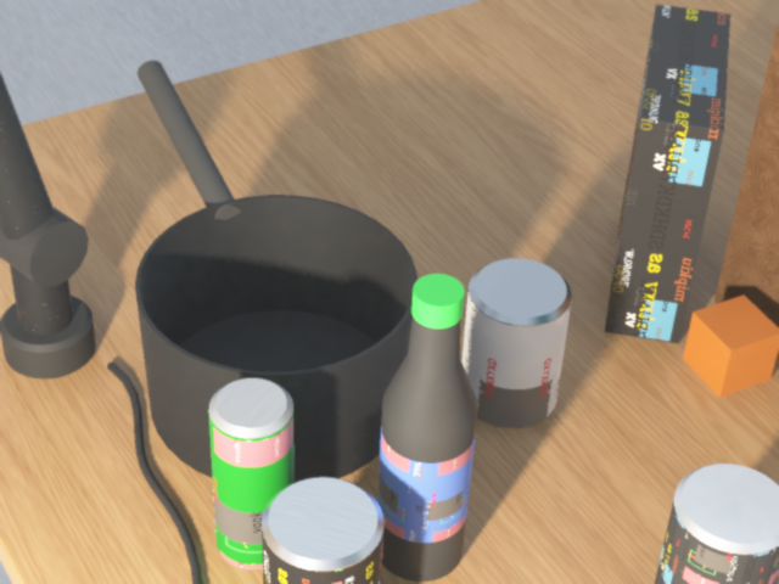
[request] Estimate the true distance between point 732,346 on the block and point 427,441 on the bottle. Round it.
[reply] about 0.32 meters
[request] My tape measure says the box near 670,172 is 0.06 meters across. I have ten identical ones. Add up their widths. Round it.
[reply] 0.6 meters
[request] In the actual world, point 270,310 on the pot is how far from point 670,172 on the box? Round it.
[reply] about 0.33 meters
